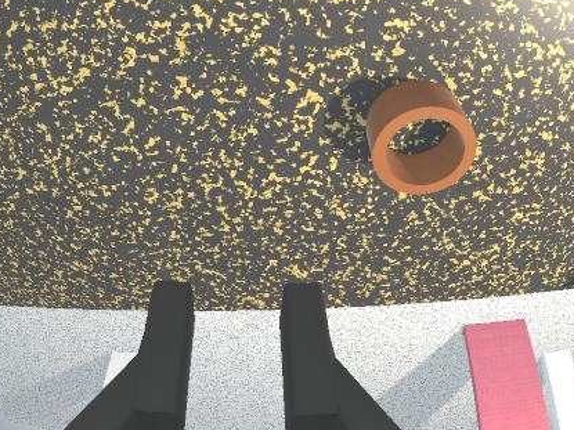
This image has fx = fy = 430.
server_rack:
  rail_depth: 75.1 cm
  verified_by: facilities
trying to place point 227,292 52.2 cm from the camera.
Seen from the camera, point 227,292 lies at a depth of 62.5 cm.
